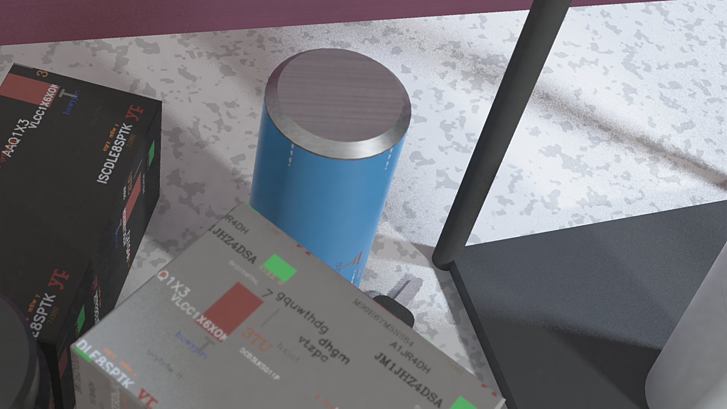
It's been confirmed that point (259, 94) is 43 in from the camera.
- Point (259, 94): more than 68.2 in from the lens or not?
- No
